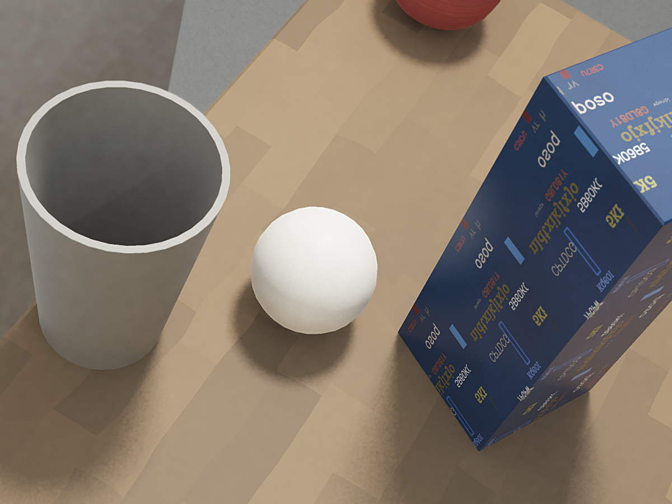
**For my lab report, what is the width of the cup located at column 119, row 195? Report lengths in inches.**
~2.9 in

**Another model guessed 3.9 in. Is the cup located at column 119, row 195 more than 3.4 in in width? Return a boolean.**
false

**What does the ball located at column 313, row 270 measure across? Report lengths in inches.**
~2.2 in

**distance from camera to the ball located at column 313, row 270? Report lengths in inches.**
~20.8 in

